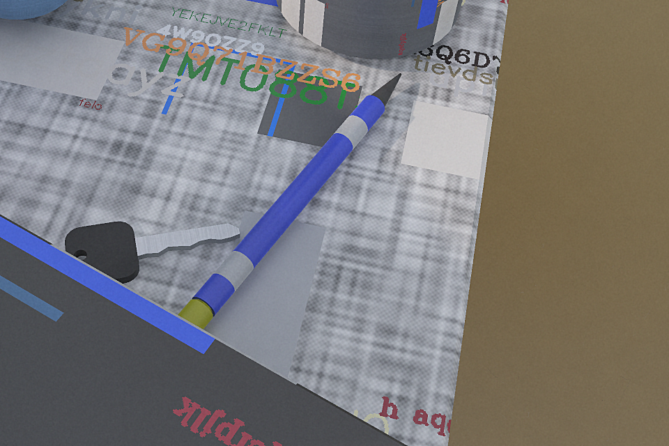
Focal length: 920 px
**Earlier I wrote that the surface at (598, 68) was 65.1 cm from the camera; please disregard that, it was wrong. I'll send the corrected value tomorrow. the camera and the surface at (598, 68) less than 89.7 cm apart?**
No.

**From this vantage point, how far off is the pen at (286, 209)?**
29.4 cm.

